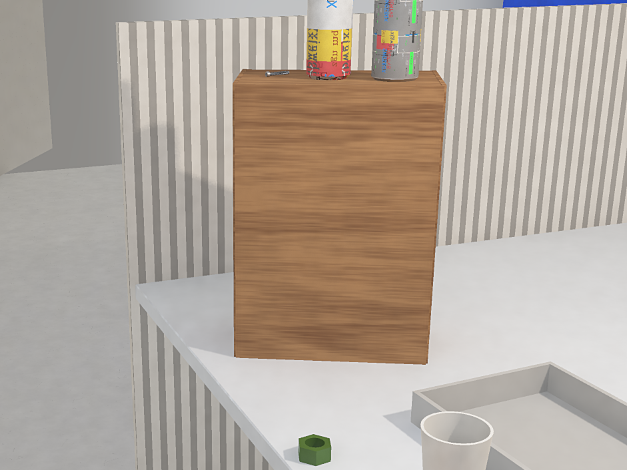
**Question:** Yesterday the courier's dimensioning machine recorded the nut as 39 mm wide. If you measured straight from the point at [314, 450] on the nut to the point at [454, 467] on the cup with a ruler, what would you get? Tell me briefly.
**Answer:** 211 mm

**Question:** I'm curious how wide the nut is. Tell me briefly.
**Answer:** 39 mm wide.

